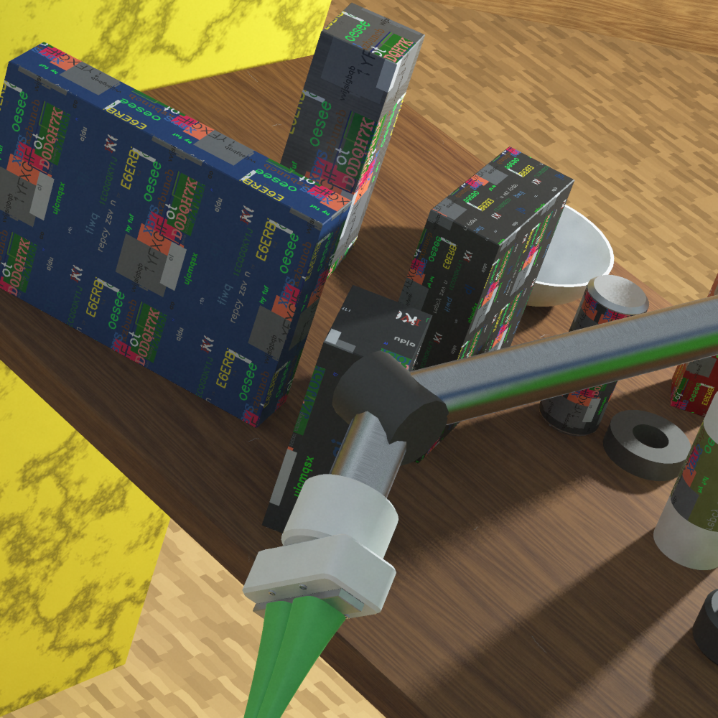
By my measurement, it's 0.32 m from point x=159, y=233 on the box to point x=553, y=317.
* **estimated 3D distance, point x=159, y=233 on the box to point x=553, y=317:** 0.32 m
